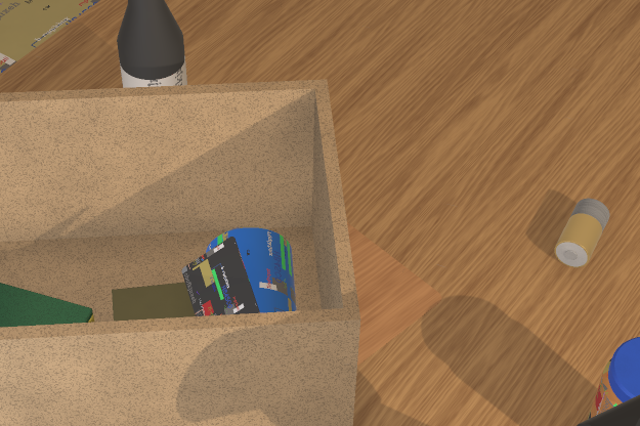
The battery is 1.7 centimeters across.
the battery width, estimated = 1.7 centimeters
